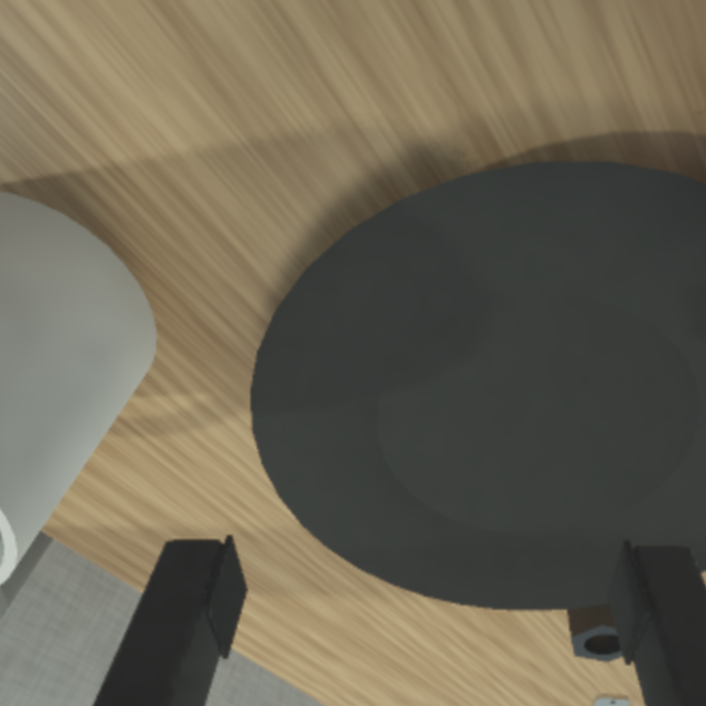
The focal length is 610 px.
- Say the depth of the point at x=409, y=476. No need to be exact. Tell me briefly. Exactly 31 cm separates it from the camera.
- Depth: 31 cm.
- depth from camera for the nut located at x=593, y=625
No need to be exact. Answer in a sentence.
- The depth is 34 cm.
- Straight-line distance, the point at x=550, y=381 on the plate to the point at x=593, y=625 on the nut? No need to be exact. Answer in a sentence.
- It comes to 18 cm.
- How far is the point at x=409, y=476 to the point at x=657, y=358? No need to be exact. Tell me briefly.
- 13 cm
